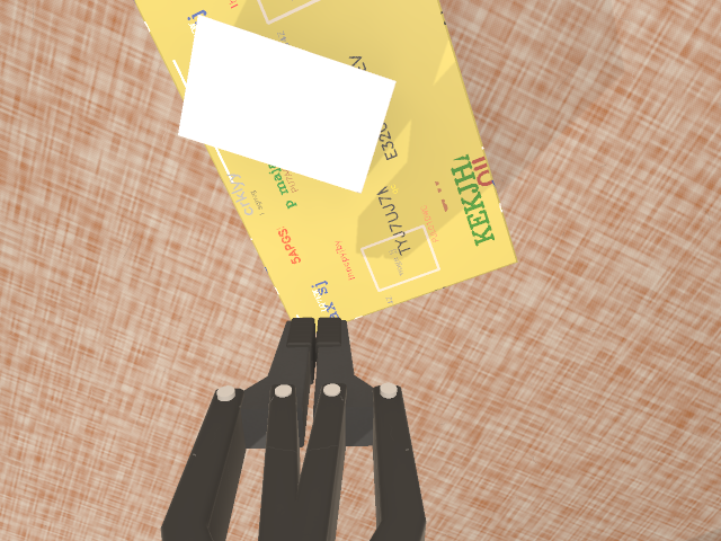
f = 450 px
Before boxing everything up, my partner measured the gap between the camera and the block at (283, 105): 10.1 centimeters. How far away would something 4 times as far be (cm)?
40.4
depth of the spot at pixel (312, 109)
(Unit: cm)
10.1
